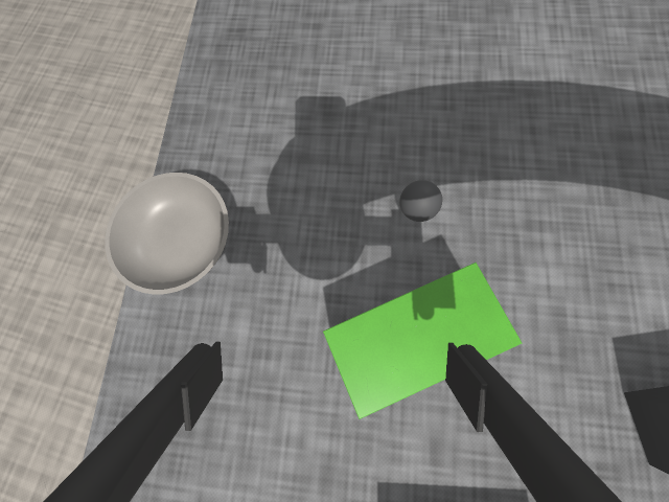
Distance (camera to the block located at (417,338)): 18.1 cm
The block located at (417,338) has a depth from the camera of 18.1 cm.
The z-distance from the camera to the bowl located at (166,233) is 26.2 cm.
